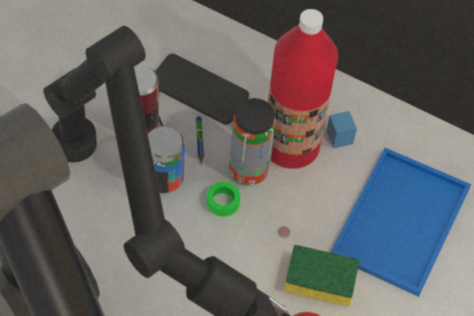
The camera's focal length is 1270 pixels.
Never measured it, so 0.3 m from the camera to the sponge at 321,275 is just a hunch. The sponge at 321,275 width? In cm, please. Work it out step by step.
Depth ≈ 179.7 cm
Edge pixels: (316, 298), (327, 252)
Apparent size = √((327 - 316)² + (298 - 252)²) = 47 px
True size = depth × apparent size / focal length = 179.7 × 47 / 1270 = 6.7 cm
